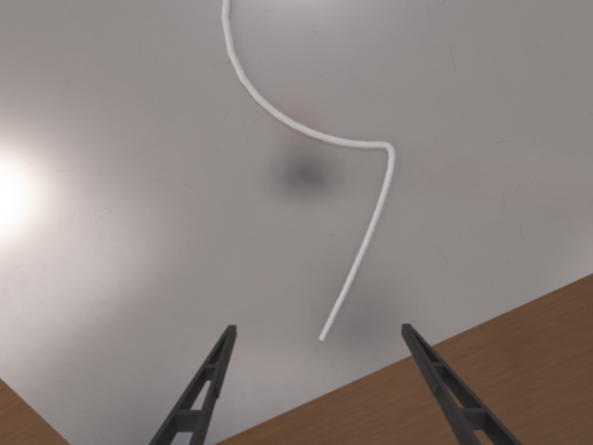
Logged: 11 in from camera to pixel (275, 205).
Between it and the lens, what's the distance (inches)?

11 in

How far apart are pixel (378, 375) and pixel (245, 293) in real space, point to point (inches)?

~50.2 in

